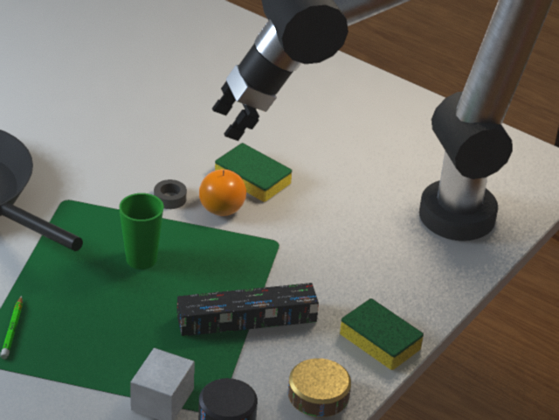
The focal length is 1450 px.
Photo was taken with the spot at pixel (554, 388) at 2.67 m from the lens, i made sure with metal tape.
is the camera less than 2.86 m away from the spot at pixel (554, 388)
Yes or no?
yes

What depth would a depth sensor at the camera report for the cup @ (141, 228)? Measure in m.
about 1.85 m

